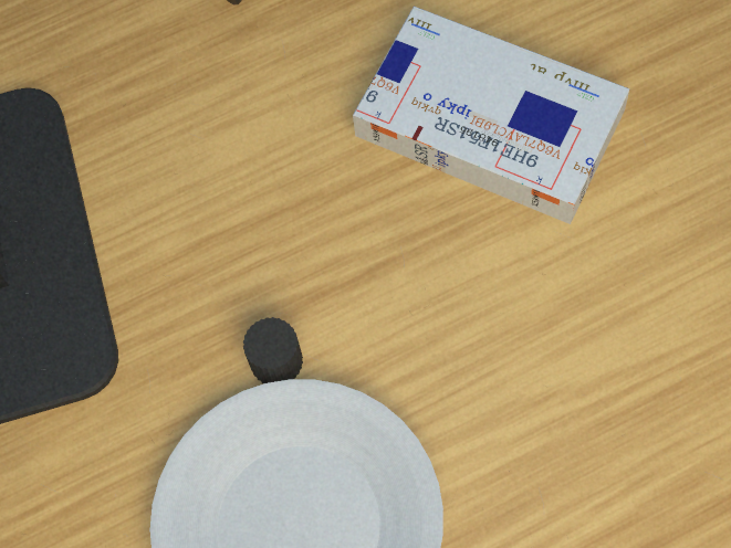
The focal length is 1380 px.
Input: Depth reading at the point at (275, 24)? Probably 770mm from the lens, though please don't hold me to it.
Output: 918mm
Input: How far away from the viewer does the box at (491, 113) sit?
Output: 851mm
